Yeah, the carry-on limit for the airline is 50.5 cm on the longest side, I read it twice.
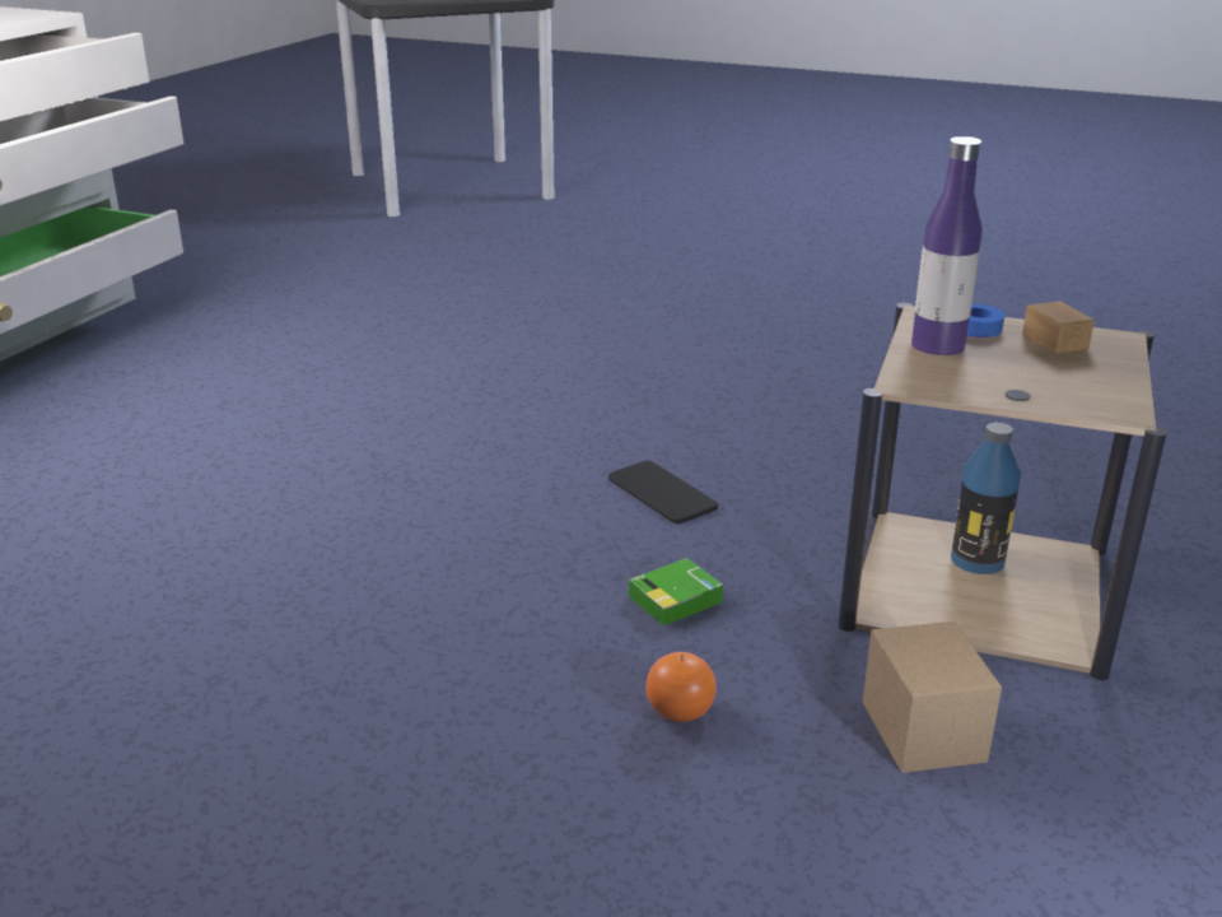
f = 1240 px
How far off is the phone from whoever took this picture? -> about 169.3 cm
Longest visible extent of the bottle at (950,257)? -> about 23.5 cm
